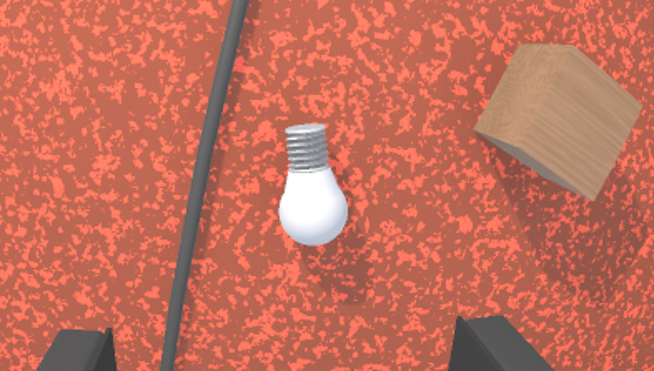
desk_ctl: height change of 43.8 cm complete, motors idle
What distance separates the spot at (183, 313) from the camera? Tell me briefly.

The camera sees the spot at (183, 313) at a depth of 24.6 cm.

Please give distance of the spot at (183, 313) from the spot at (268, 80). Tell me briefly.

Between the spot at (183, 313) and the spot at (268, 80), the distance is 11.5 cm.

